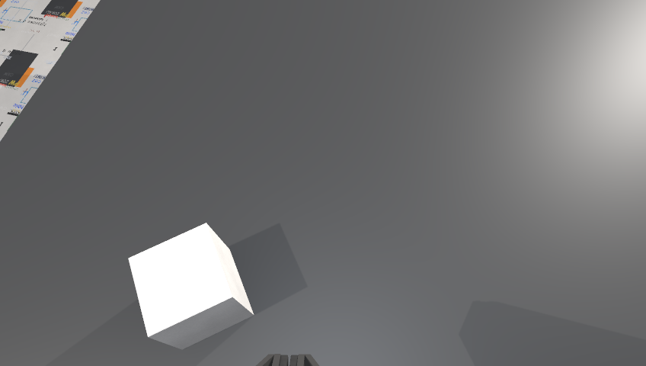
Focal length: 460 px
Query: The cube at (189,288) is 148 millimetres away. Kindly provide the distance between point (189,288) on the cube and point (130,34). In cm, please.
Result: 16.4 cm
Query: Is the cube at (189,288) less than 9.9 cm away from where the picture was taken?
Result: no
